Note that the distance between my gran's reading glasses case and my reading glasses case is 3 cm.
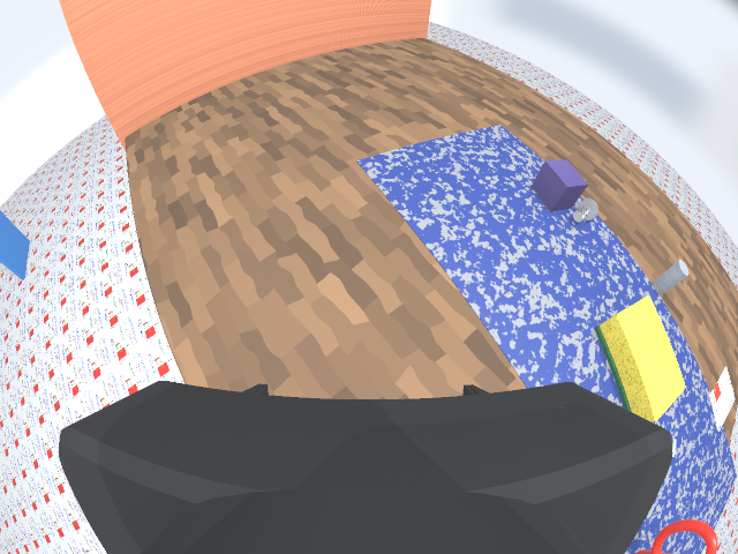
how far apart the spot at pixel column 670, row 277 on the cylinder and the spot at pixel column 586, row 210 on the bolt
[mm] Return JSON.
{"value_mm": 128}
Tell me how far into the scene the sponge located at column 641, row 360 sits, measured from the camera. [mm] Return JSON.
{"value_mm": 156}
